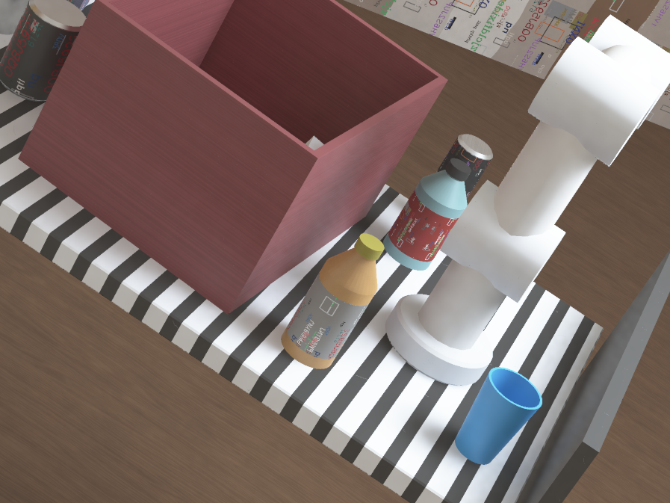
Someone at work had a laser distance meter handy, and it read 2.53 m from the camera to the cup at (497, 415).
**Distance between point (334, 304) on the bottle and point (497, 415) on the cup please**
0.27 m

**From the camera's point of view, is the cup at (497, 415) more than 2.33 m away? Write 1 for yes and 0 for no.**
1

